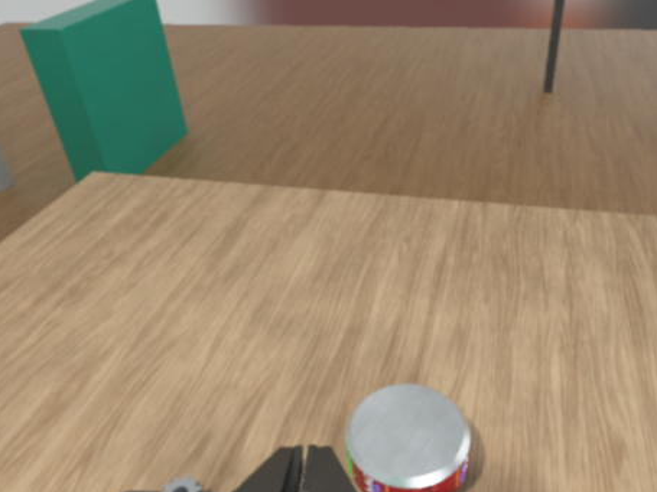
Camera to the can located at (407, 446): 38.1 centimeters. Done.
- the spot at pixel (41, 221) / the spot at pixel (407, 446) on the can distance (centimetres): 56.6
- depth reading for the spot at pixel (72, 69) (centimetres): 224.3
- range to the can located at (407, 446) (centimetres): 38.1
